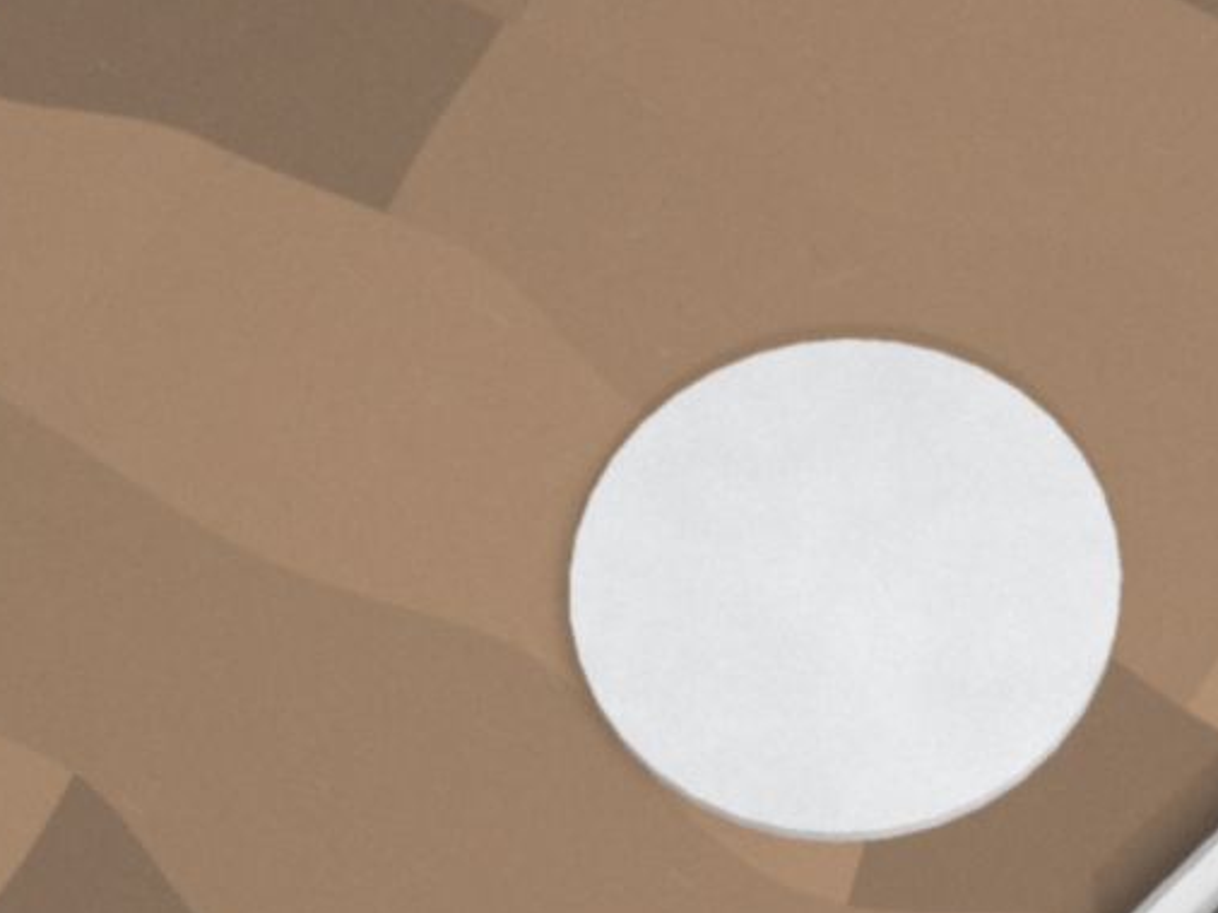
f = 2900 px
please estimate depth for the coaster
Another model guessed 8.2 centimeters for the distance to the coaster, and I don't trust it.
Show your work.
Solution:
Real size ~ 9.2 cm
Edges: (571, 590), (1118, 590)
Size in pixels = 1118 - 571 = 547 px
Depth = focal length * real size / size in pixels = 2900 * 9.2 / 547 = 48.8 cm
